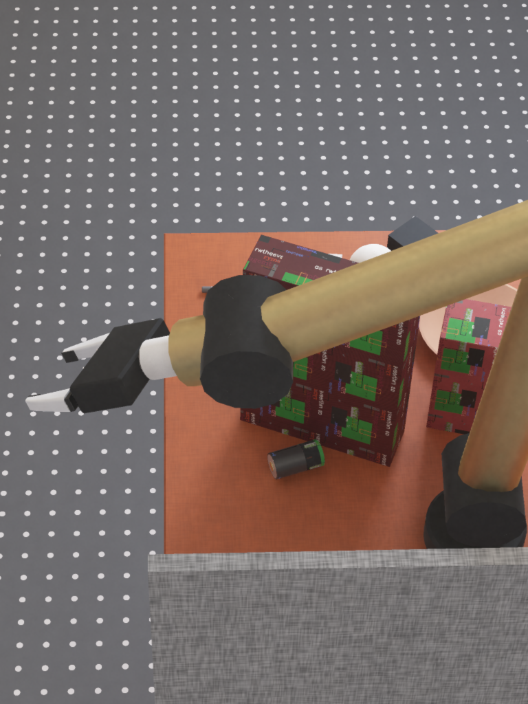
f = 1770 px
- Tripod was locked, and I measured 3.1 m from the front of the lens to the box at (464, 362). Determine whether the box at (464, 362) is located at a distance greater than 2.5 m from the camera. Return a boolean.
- true
